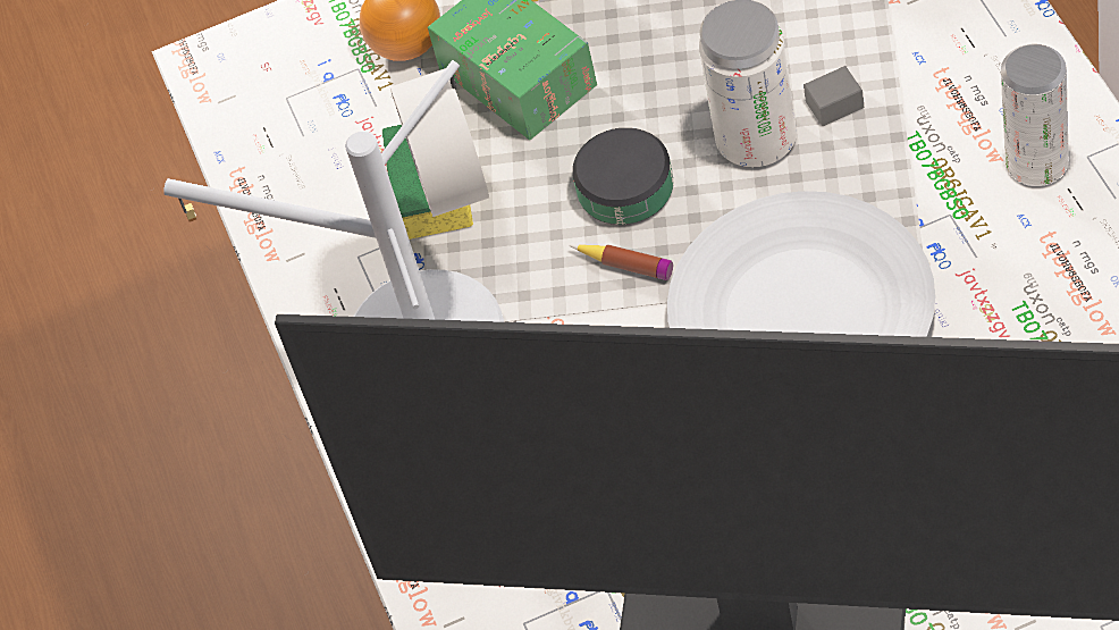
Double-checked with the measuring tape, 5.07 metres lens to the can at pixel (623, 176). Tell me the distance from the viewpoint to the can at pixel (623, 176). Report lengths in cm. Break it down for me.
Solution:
Distance from the camera: about 507.0 cm, as given
There's nothing to calculate: the depth is 507.0 cm.
